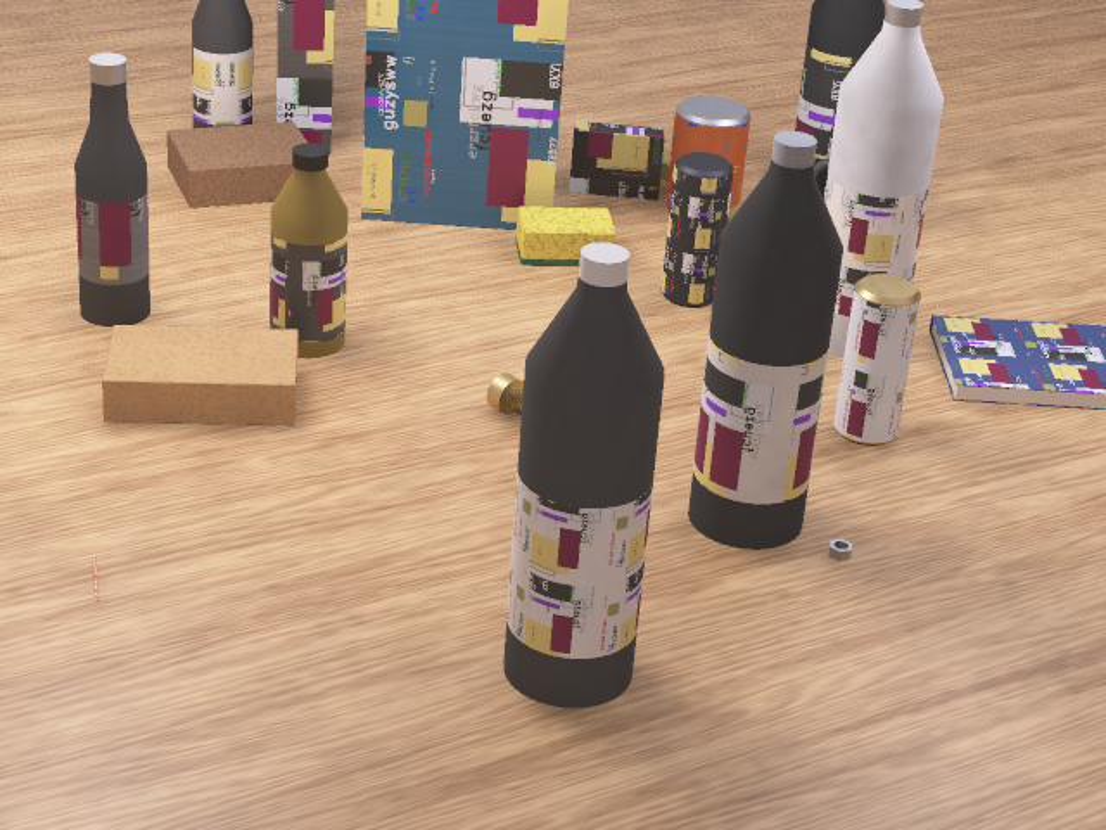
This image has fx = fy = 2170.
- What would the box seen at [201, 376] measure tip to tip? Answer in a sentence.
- It's 0.15 metres long.
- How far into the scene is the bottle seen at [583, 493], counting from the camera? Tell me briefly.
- Maybe 1.36 metres.
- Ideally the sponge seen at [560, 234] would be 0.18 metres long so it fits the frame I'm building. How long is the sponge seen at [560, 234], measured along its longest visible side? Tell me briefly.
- close to 0.09 metres
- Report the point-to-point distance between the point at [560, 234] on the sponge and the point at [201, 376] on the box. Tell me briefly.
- Around 0.44 metres, point to point.
